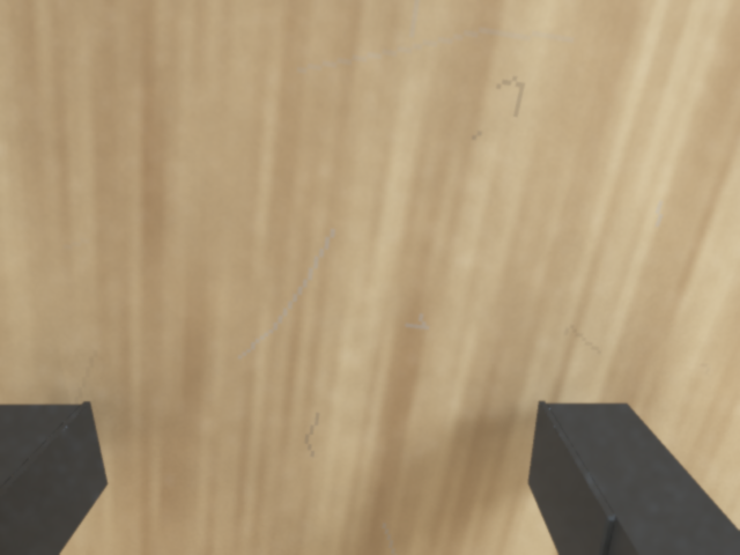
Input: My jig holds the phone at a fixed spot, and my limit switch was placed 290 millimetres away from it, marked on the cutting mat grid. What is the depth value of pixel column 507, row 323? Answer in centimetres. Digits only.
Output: 9.1
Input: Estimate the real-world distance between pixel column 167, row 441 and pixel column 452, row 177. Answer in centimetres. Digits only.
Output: 7.5
